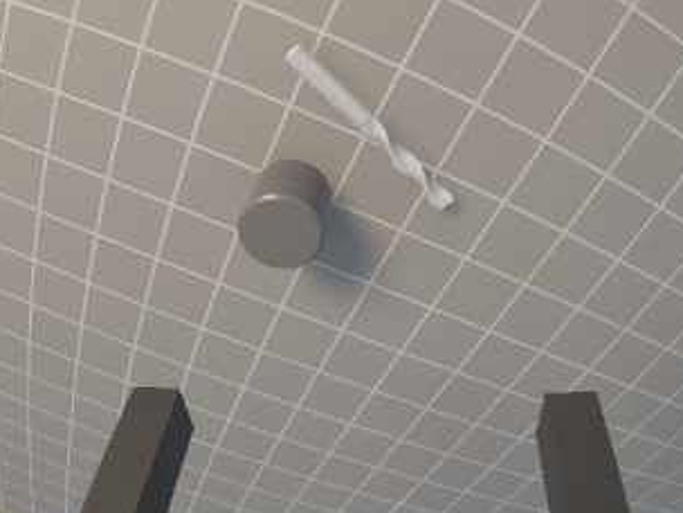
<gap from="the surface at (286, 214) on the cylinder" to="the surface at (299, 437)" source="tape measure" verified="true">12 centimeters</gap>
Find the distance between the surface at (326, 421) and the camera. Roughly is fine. 23 centimeters
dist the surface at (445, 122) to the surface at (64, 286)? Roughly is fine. 14 centimeters
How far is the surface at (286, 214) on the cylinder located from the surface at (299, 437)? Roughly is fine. 12 centimeters
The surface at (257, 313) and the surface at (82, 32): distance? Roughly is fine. 11 centimeters
